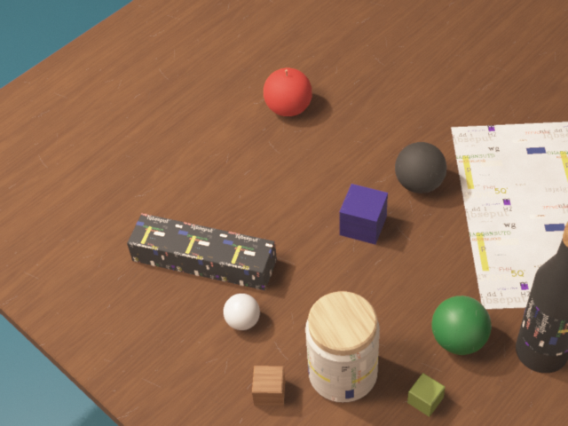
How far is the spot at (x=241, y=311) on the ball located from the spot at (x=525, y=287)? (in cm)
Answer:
34.5
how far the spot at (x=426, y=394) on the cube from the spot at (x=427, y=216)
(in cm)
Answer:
26.9
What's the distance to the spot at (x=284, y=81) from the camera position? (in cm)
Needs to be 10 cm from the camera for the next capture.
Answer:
127.7
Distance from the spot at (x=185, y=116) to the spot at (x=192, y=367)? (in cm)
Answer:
40.8
